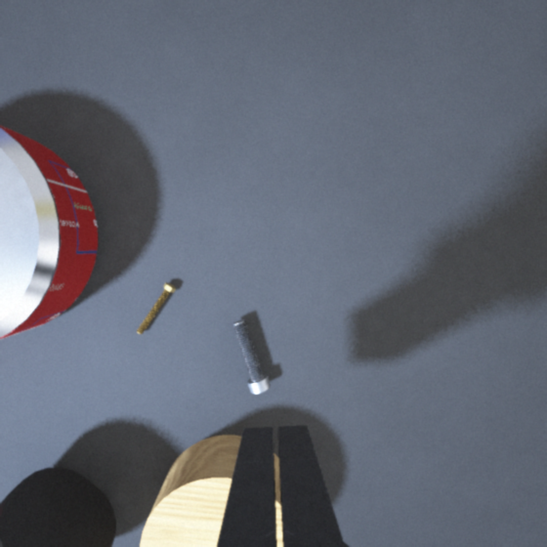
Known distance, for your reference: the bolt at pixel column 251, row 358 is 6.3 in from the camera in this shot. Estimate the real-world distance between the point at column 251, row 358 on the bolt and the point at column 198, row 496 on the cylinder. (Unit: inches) 2.4 in
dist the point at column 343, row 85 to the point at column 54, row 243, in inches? 5.7 in
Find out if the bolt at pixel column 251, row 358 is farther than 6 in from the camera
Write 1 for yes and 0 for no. 1
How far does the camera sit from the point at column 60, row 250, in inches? 5.1 in
